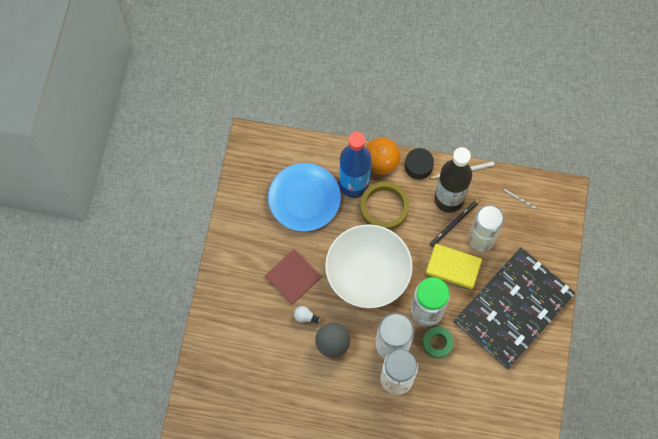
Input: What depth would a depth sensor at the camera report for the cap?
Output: 7.3 ft
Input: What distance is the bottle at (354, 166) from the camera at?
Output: 6.9 ft
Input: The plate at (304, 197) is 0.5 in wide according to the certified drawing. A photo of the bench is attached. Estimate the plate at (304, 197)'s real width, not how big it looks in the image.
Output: I think there's been a mix-up: it looks like 0.5 ft, not 0.5 in.
